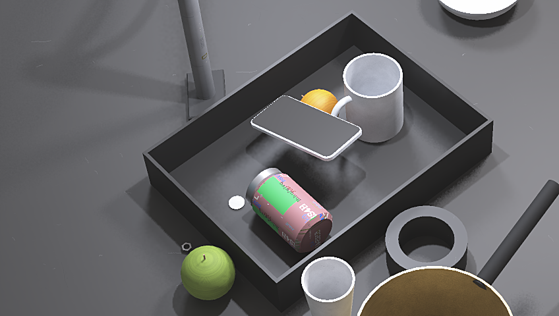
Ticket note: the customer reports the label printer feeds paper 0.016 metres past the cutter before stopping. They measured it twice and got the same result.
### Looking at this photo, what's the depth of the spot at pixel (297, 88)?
The camera is separated from the spot at pixel (297, 88) by 2.13 metres.

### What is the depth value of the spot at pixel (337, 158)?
The distance between the lens and the spot at pixel (337, 158) is 2.04 metres.

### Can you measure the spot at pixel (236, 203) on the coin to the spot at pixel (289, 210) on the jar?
Measured point to point, the spot at pixel (236, 203) on the coin and the spot at pixel (289, 210) on the jar are 0.12 metres apart.

